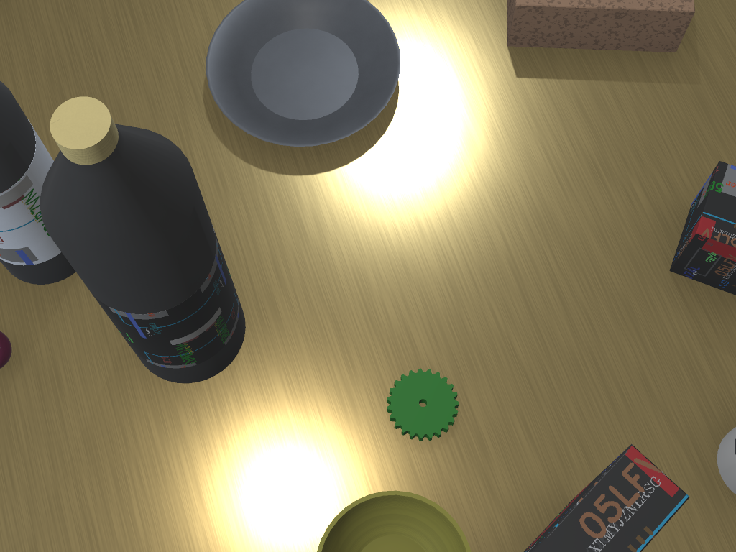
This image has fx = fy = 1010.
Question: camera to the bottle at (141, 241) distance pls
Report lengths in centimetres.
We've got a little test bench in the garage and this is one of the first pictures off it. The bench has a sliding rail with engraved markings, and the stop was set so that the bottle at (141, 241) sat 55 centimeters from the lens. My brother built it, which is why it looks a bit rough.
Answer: 55 centimeters

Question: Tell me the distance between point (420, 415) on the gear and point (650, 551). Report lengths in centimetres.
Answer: 19.1 centimeters

